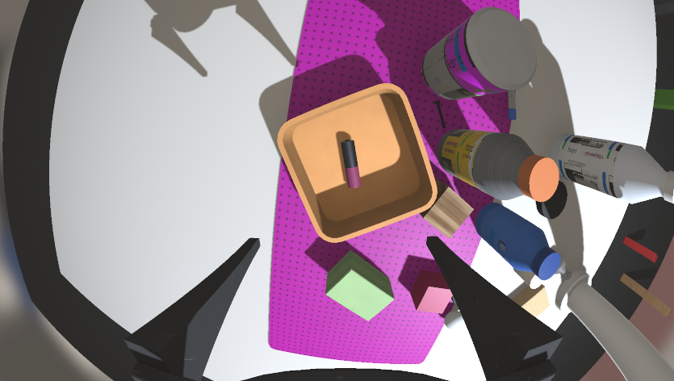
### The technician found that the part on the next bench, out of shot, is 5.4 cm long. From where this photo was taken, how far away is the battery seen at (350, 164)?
26.8 cm

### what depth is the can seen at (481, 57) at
14.1 cm

